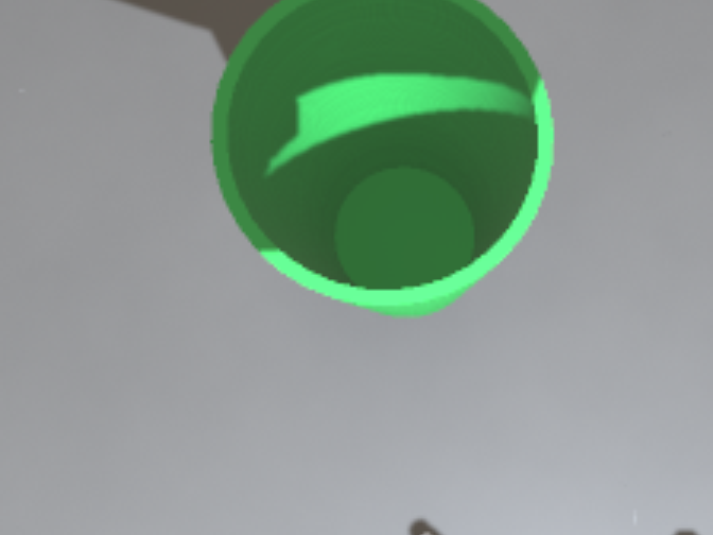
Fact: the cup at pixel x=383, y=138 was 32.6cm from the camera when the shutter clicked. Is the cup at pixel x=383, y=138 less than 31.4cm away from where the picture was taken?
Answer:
no
